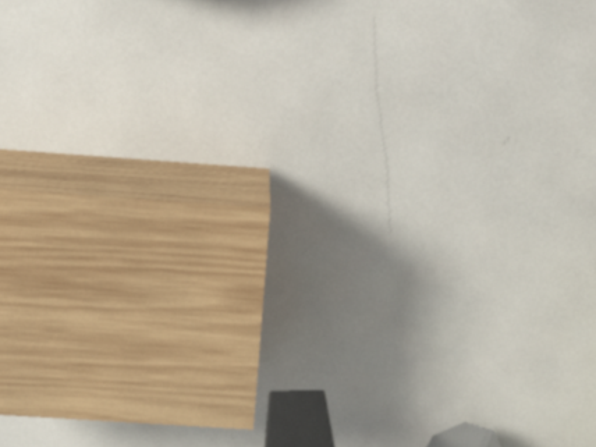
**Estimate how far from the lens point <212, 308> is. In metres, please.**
0.228

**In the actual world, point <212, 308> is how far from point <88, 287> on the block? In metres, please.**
0.027

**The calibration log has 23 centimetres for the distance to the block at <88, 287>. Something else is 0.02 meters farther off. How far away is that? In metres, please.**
0.25

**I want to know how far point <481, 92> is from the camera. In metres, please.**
0.259

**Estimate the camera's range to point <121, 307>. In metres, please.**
0.232

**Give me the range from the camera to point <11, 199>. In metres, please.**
0.224

